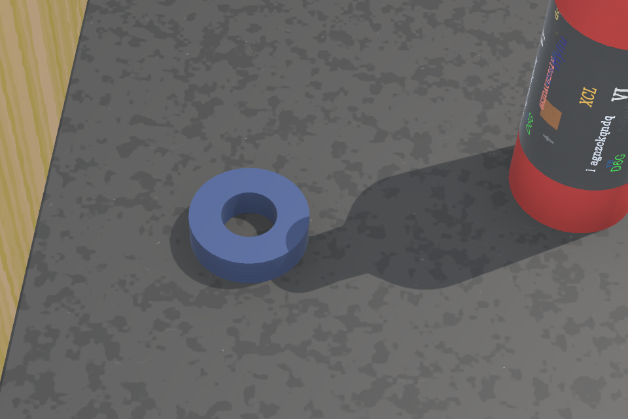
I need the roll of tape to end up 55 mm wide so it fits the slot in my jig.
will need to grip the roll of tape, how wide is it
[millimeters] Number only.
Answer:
67
